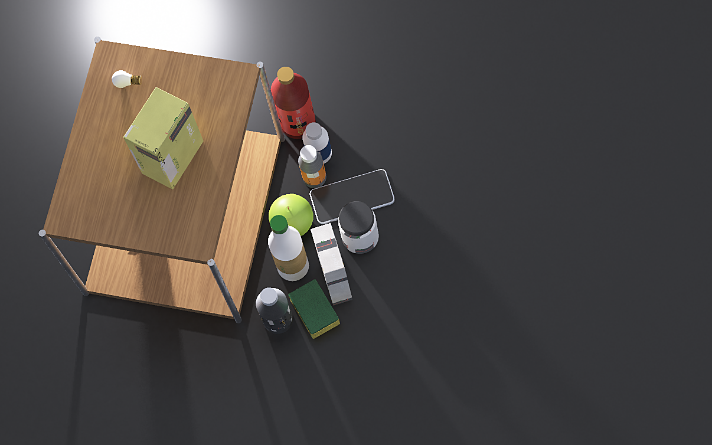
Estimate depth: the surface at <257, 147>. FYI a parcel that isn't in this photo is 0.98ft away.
10.4ft.

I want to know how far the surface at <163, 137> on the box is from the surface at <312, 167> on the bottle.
1.5ft.

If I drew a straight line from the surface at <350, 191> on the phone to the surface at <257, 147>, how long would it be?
0.7ft.

